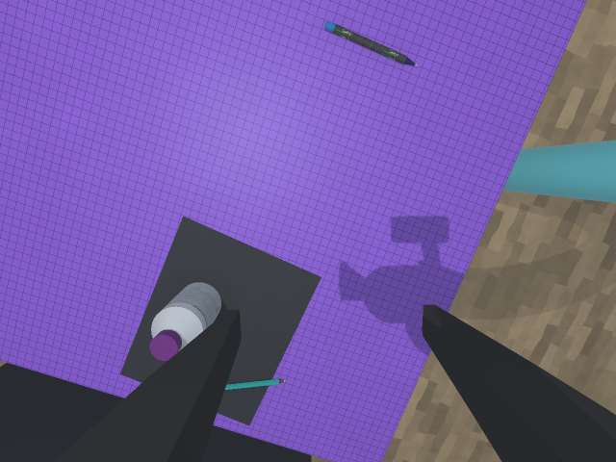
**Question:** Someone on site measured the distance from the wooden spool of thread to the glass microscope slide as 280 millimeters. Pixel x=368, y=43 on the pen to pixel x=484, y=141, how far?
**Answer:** Roughly 198 millimeters.

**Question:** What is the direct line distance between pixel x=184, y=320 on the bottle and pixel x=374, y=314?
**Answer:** Roughly 260 millimeters.

